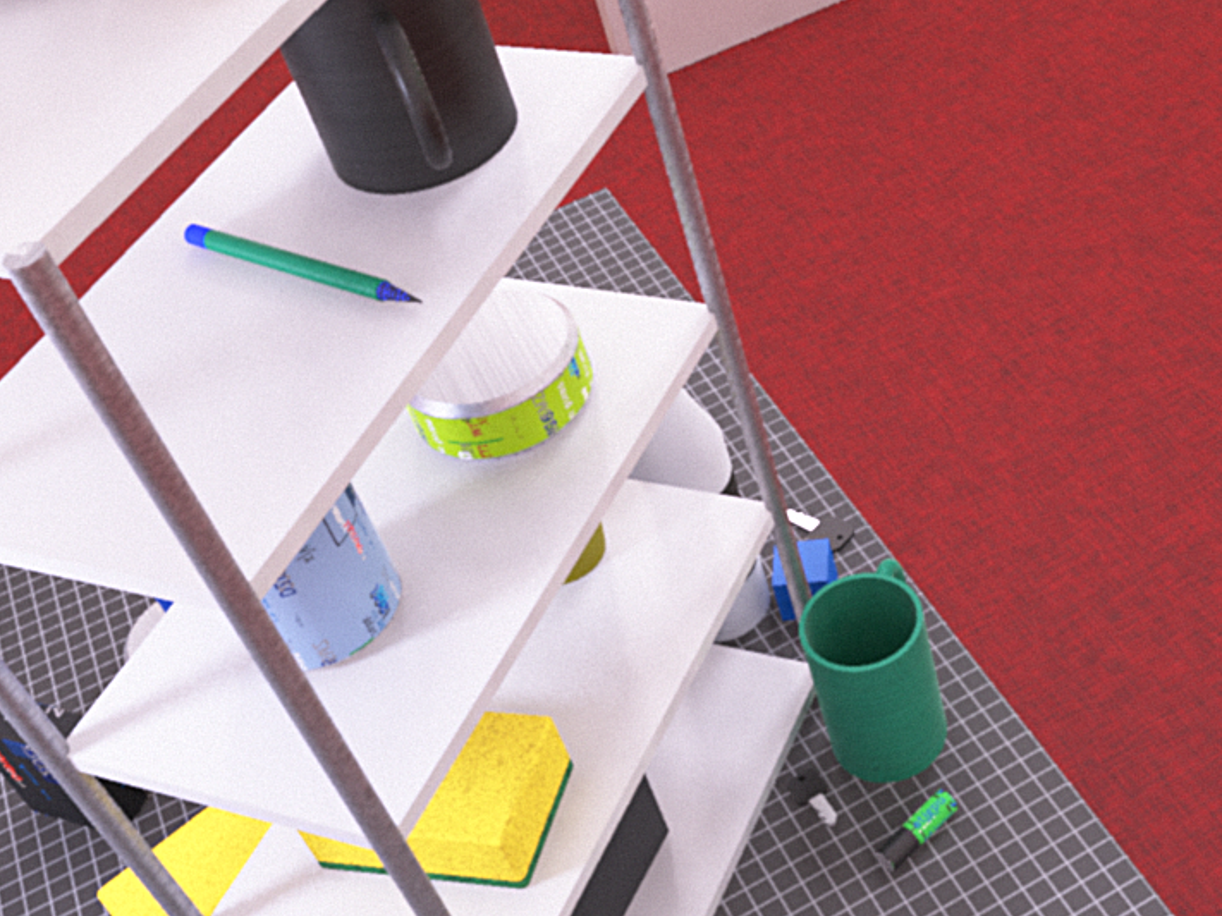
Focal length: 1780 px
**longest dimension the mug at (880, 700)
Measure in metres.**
0.116

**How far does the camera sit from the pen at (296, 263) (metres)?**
0.675

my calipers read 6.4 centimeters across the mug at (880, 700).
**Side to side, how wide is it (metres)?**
0.064

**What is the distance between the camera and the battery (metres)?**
0.954

